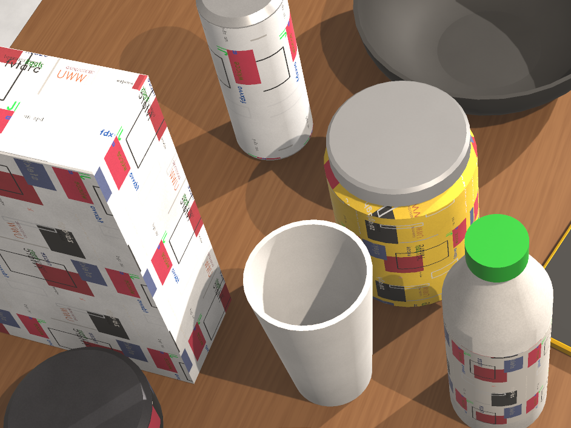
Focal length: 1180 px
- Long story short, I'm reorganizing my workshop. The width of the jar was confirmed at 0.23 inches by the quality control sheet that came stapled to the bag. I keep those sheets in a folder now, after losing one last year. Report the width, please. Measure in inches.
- It looks closer to 3.2 inches, so I'd double-check that 0.23 inches.
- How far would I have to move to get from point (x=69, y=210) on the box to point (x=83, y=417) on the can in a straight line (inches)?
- about 5.8 inches
